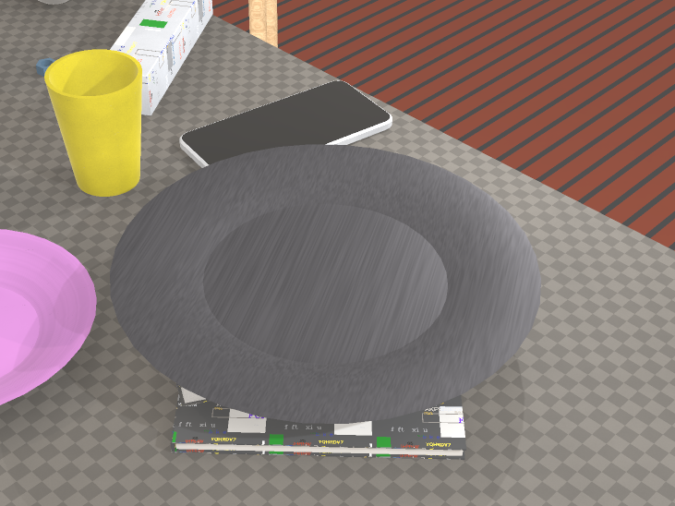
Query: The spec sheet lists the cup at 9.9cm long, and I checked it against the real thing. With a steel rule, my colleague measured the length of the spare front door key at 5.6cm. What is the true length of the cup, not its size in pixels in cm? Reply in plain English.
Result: Based on your figure, 9.9 centimetres.
